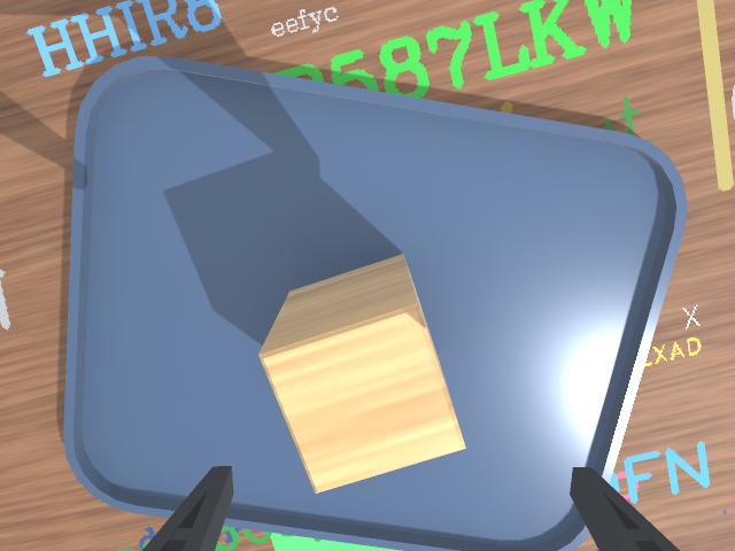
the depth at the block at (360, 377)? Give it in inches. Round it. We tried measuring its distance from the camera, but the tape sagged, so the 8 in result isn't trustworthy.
7
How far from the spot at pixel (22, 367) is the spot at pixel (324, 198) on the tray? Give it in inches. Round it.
6
